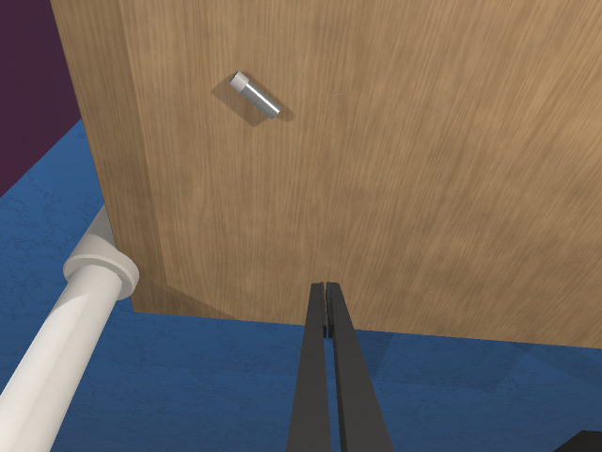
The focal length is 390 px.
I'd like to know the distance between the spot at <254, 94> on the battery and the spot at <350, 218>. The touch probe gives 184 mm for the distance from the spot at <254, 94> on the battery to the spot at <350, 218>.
184 mm
